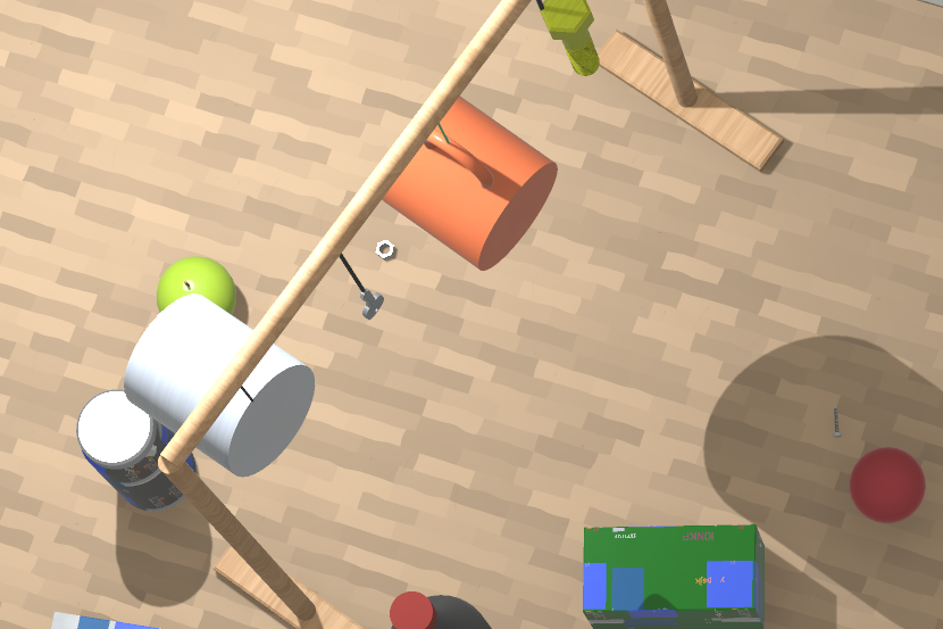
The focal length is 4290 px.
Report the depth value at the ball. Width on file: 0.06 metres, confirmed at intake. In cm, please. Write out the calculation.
Actual span ≈ 6.0 cm (from the question)
Endpoints: (849, 485), (925, 485)
Span in the image = 925 - 849 = 76 px
Distance = focal length * actual span / span in the image = 4290 * 6.0 / 76 = 338.7 cm
